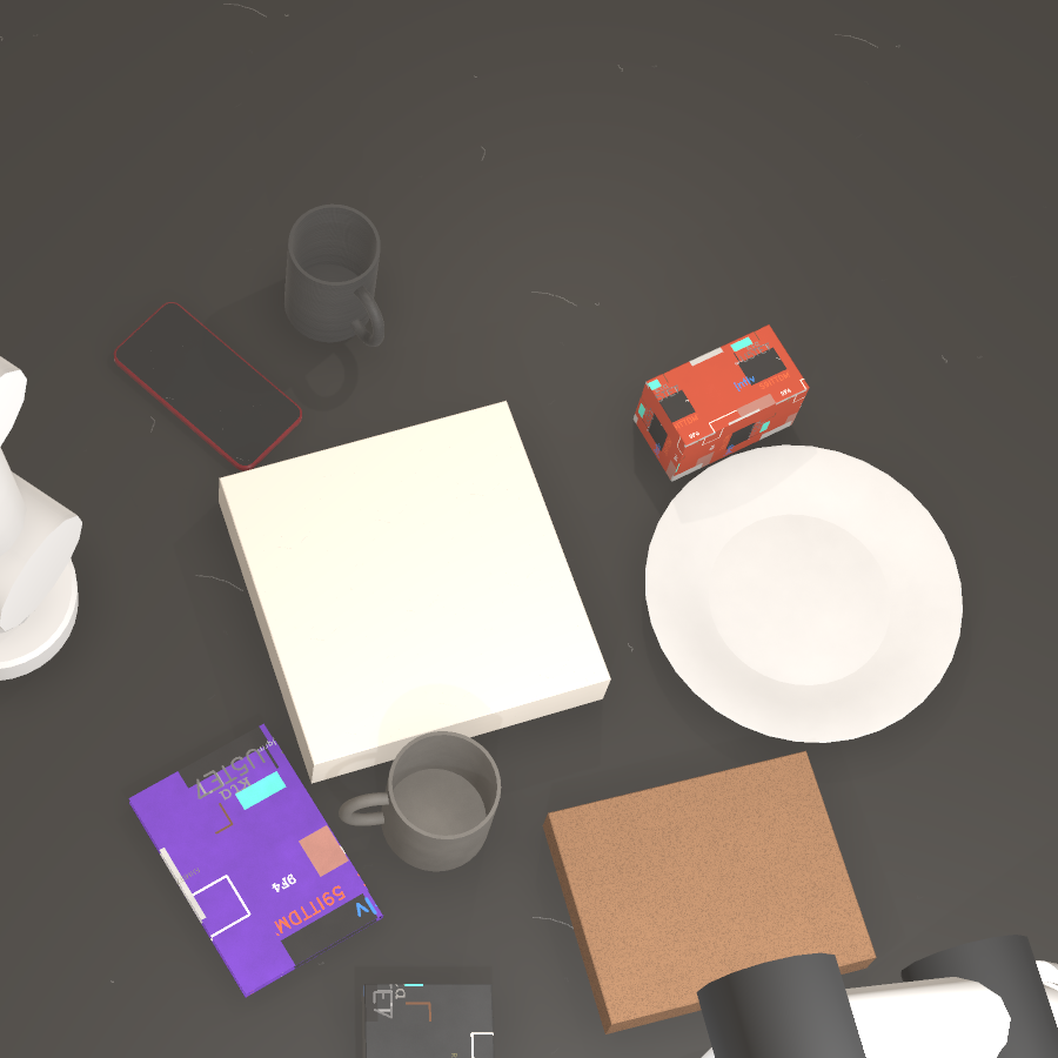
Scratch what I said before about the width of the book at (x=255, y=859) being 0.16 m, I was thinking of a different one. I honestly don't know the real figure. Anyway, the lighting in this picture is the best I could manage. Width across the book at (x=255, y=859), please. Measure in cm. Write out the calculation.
Depth ≈ 219.7 cm
Endpoints: (187, 898), (323, 818)
Size in the image = √((323 - 187)² + (898 - 818)²) = 158 px
Focal length ≈ 2800 px
True size = depth × size in the image / focal length = 219.7 × 158 / 2800 = 12.4 cm
